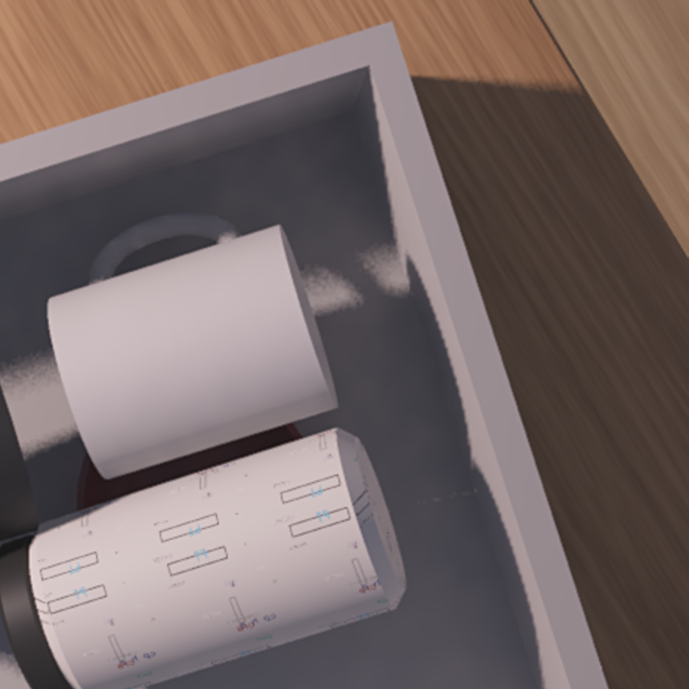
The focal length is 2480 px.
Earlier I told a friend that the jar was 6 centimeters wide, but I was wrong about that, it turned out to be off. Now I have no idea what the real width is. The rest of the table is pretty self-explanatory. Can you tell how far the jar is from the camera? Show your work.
Real size ~ 7.5 cm
Edges: (168, 482), (225, 661)
Size in the image = sqrt((225 - 168)**2 + (661 - 482)**2) = 188 px
Depth = focal length * real size / size in the image = 2480 * 7.5 / 188 = 98.9 cm
